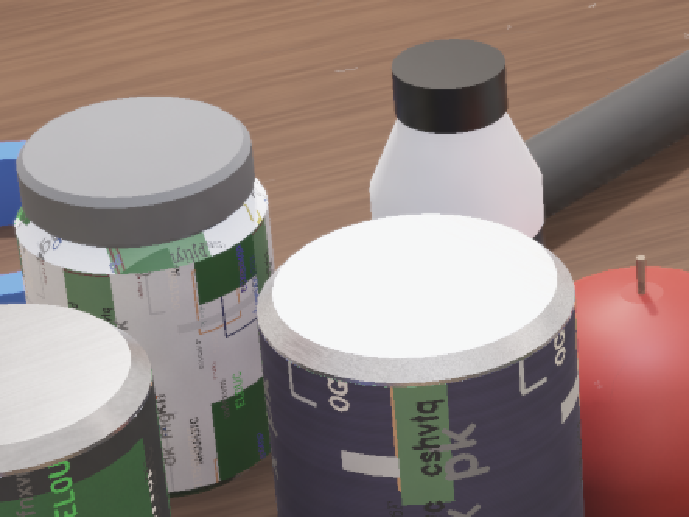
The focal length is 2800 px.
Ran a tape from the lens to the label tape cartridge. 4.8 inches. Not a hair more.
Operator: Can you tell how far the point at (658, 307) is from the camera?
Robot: The distance between the lens and the point at (658, 307) is 27.8 inches.
